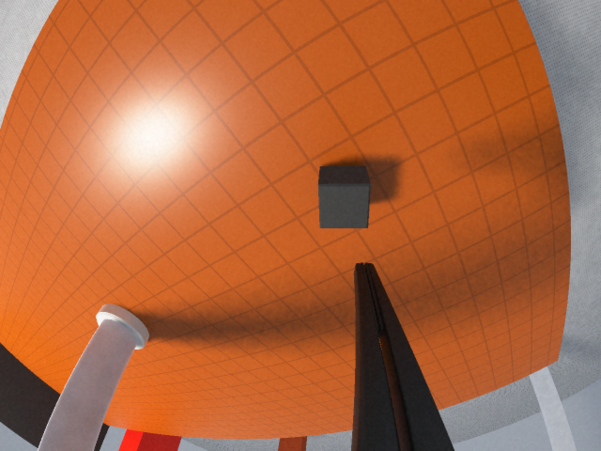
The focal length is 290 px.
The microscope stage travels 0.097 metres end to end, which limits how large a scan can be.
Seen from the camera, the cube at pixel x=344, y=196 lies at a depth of 0.197 metres.
